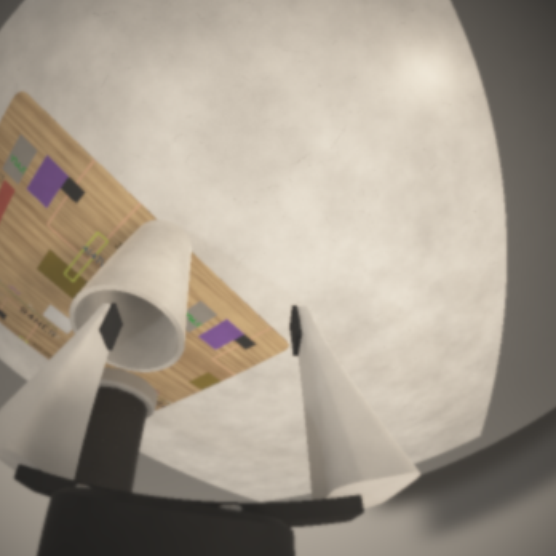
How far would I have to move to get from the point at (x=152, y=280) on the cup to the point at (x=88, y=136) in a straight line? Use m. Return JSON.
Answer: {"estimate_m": 0.116}
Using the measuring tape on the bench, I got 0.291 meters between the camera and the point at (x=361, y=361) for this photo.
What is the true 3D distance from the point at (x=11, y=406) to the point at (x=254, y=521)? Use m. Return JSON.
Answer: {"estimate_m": 0.074}
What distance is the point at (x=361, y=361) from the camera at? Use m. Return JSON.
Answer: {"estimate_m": 0.291}
